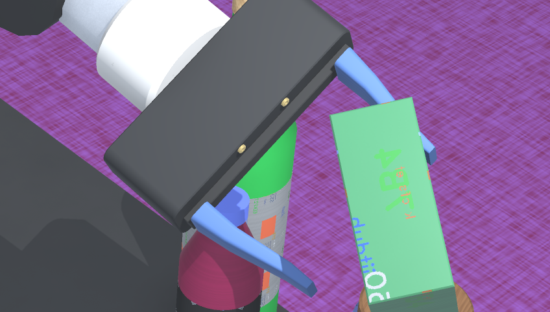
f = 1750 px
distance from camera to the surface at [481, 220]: 271.2 centimetres.
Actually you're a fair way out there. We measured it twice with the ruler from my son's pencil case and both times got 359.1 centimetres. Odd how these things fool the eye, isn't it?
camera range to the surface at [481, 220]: 359.1 centimetres.
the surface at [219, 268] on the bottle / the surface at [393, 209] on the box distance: 50.1 centimetres.
